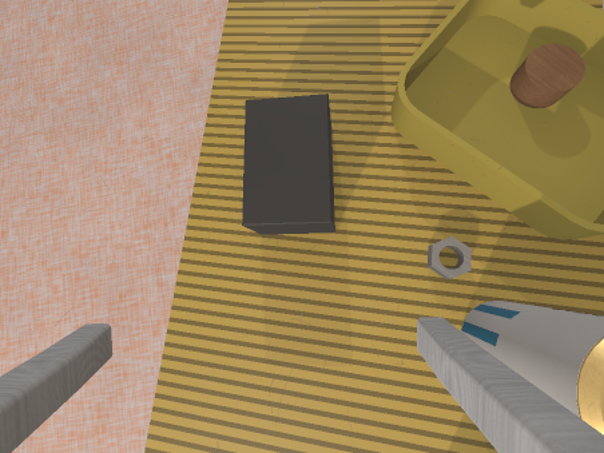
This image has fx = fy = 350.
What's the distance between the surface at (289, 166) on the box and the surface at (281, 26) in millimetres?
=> 162mm
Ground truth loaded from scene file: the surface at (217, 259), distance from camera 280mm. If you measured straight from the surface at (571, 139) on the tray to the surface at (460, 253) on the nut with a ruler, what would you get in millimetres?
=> 120mm
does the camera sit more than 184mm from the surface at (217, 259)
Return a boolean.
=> true
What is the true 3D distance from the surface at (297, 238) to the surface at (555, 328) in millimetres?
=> 168mm
